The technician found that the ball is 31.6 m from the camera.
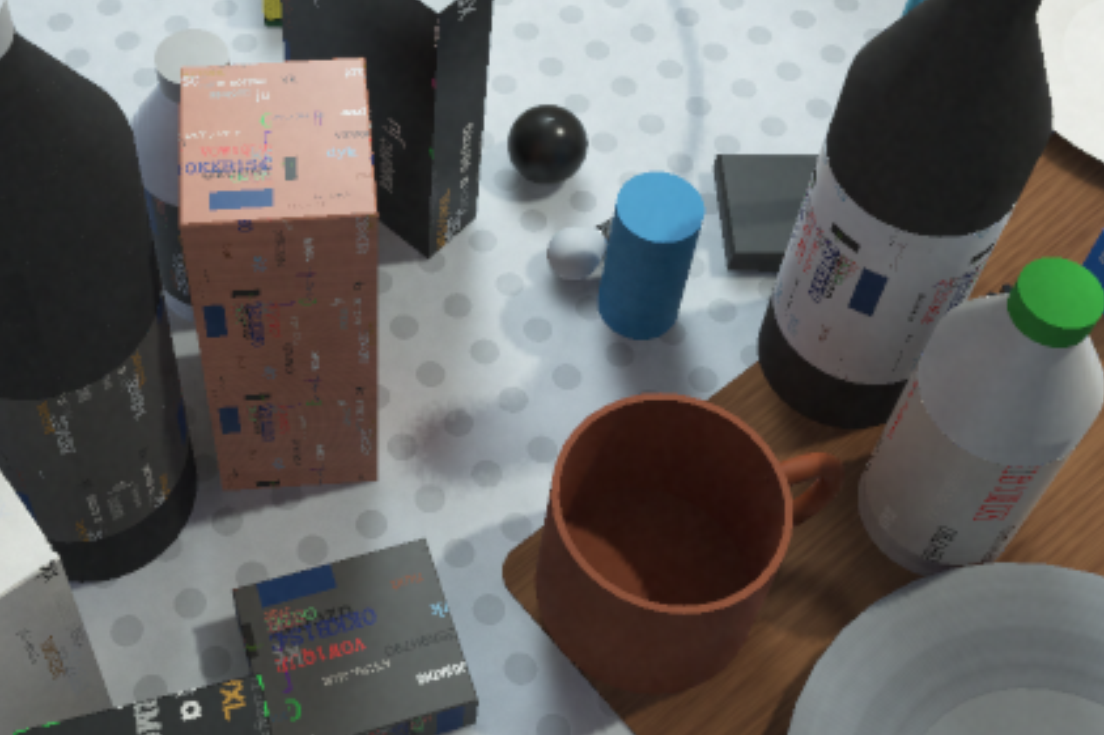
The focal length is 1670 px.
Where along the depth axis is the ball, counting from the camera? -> It looks closer to 31.6 inches, so I'd double-check that 31.6 m.
